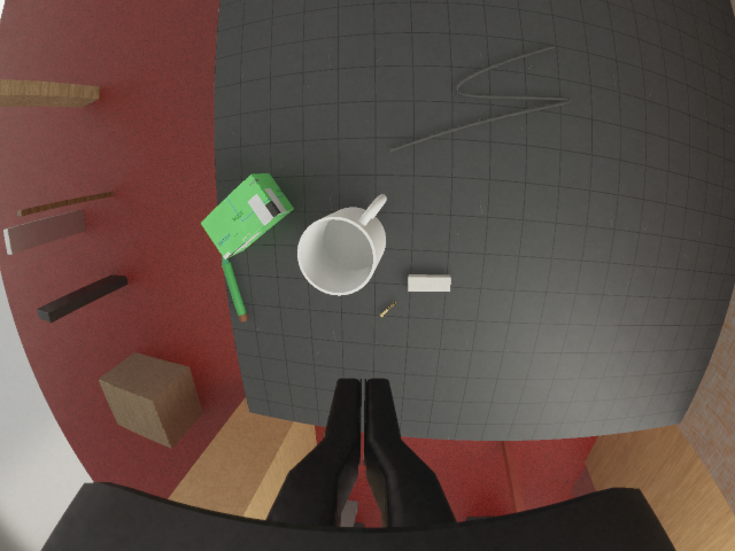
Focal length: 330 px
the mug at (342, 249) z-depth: 46.2 cm
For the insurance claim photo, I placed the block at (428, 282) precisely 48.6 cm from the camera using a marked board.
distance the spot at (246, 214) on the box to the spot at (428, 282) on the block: 28.5 cm
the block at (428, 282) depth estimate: 48.6 cm
